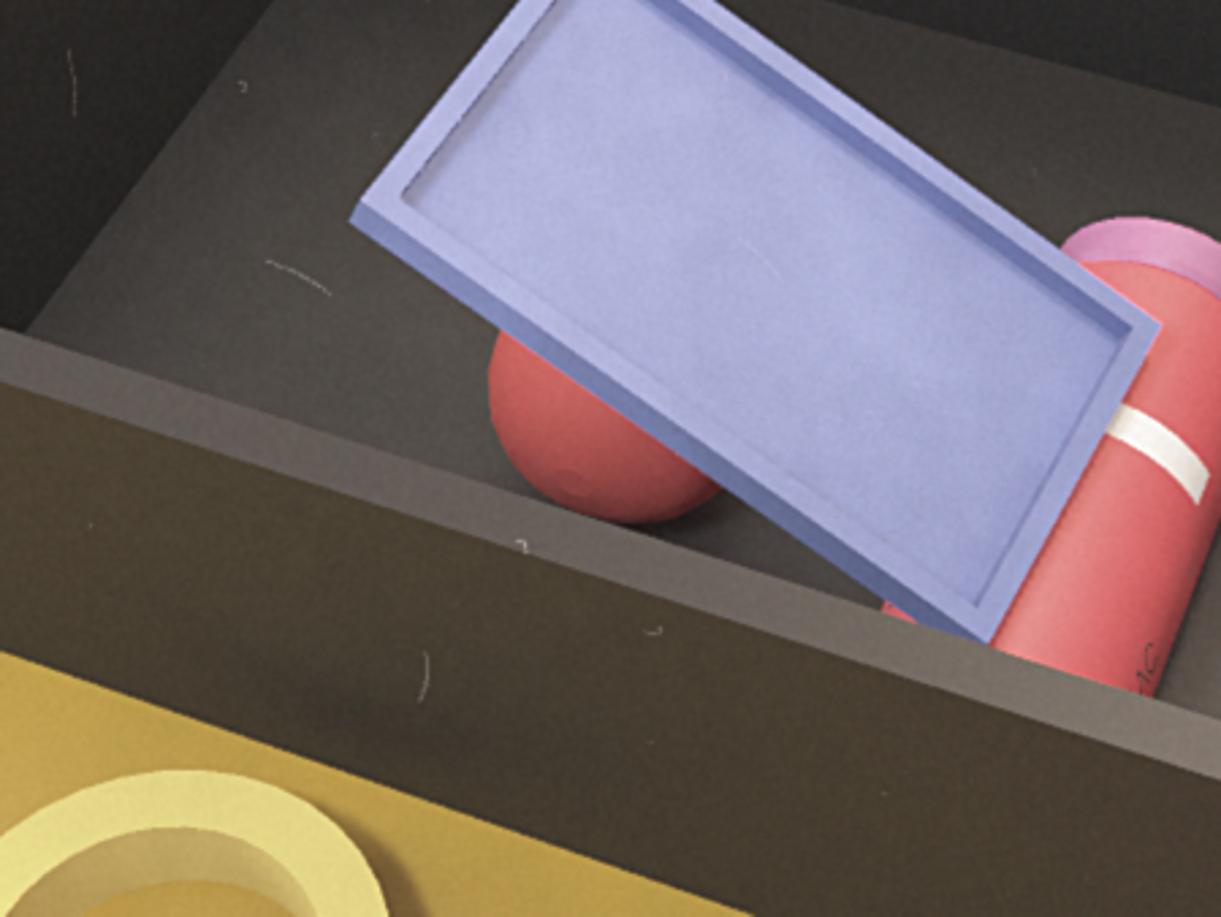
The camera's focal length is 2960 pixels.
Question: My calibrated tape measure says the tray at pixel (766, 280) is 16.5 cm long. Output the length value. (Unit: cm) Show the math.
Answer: Physical size = 16.5 cm (given)
There's nothing to calculate: the length is 16.5 cm.
